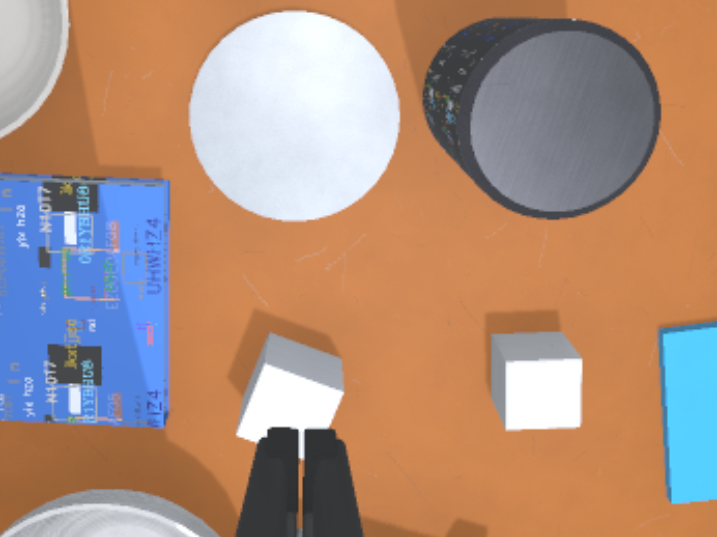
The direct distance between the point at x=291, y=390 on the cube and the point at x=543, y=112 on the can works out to 7.3 inches.
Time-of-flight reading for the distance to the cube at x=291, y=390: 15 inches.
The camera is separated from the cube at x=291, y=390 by 15 inches.
